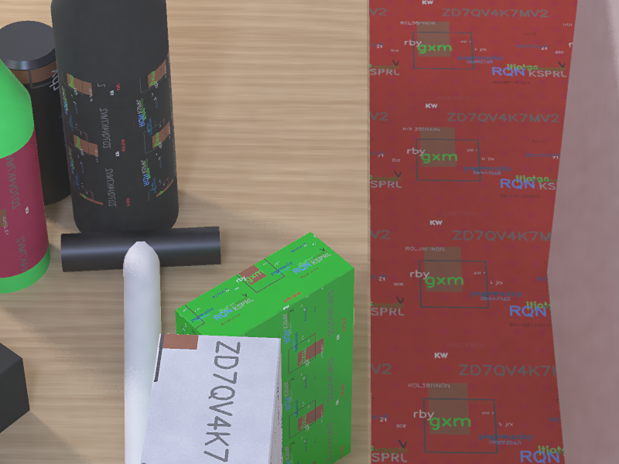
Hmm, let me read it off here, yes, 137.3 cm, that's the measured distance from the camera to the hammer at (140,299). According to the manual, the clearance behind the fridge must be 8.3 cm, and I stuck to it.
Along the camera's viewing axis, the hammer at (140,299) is 137.3 cm out.
